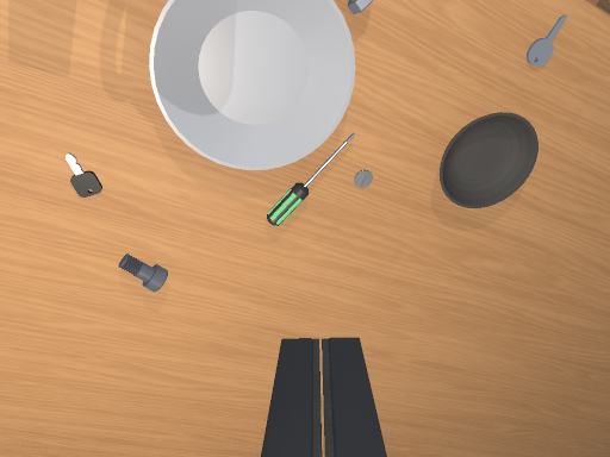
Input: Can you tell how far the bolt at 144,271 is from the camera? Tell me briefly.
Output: It's about 430 mm away.
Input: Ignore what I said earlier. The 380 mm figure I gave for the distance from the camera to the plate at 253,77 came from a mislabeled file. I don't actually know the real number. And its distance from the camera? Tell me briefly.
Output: Approximately 367 mm.
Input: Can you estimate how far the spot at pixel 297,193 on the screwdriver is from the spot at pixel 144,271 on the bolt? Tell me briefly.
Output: Roughly 165 mm.
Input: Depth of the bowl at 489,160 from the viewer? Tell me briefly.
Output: It's about 445 mm away.
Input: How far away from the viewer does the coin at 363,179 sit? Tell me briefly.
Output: It's 435 mm away.
